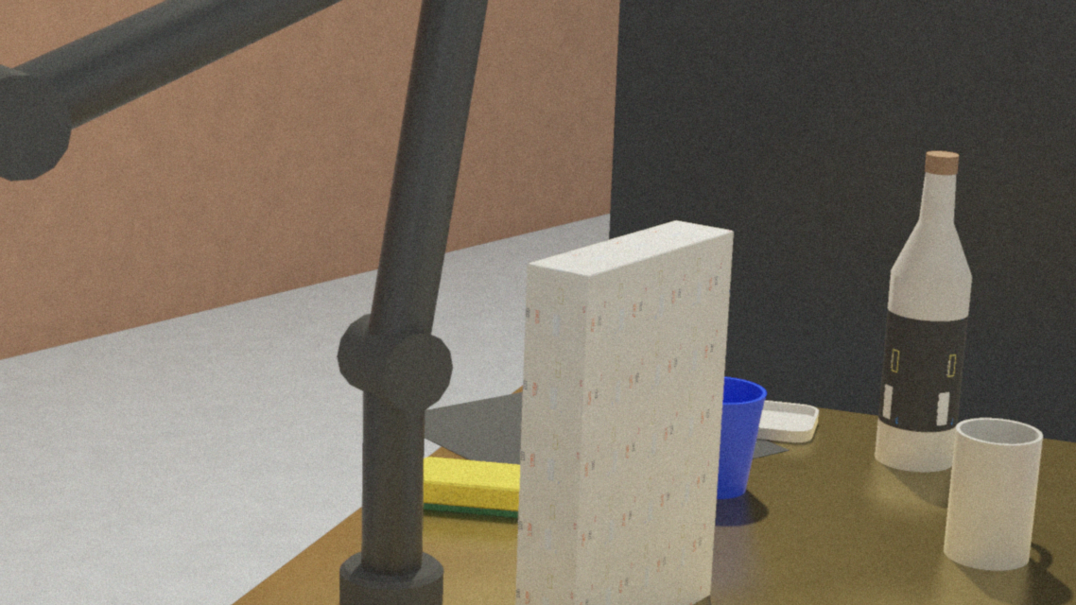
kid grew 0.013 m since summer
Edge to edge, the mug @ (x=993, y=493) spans 0.07 m.
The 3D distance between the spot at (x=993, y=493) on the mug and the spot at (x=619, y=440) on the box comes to 0.39 m.
